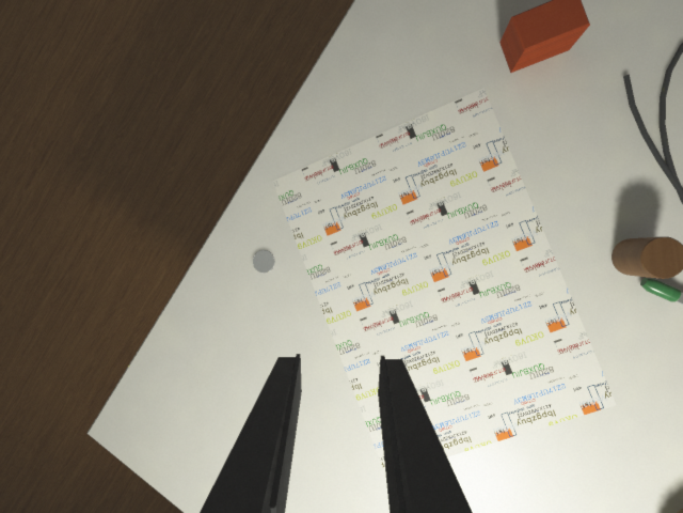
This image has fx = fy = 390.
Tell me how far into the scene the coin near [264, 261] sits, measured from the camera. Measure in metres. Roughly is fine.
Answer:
Approx. 0.38 m
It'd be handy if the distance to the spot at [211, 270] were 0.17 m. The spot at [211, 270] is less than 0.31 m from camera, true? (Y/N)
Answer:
N
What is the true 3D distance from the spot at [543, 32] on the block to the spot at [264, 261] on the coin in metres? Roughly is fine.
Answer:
Approx. 0.3 m
